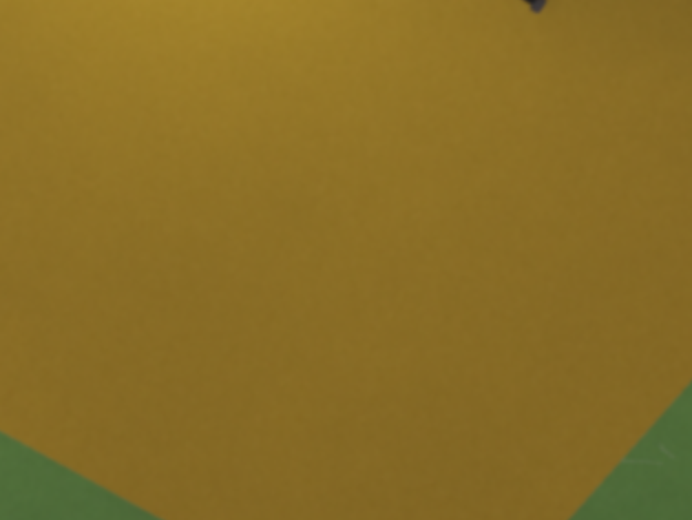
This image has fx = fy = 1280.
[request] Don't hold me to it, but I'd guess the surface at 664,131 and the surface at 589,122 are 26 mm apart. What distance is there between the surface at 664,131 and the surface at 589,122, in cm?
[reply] 2
